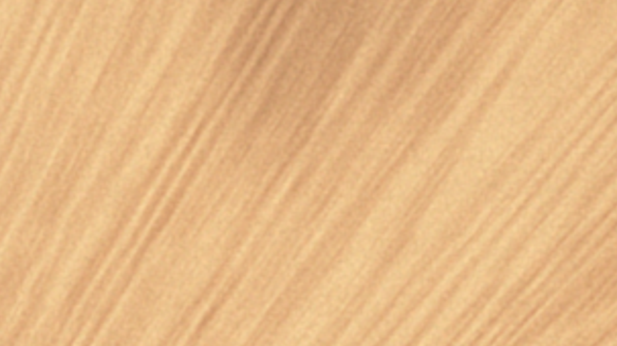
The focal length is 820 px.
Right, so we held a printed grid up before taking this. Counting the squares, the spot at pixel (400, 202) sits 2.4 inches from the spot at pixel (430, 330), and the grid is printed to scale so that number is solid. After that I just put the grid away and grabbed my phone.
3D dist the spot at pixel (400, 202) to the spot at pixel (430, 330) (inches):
2.4
